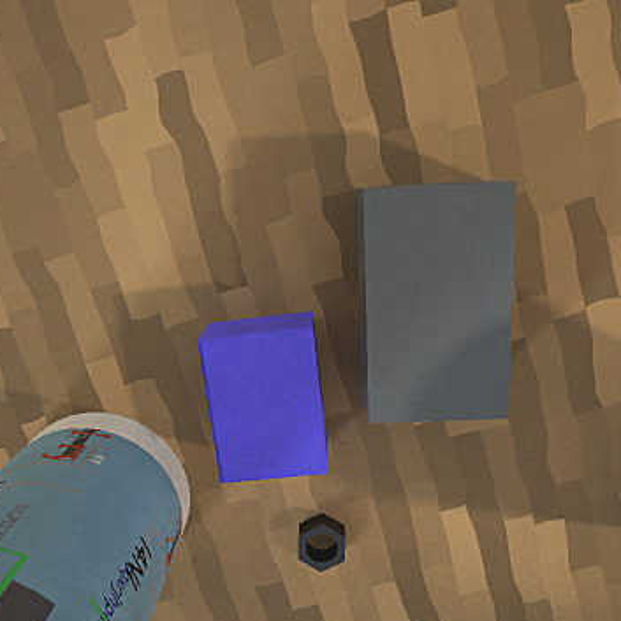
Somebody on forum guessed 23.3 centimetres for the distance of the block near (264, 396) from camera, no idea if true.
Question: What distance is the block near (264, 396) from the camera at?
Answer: 19.9 centimetres

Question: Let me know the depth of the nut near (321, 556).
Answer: 23.2 centimetres

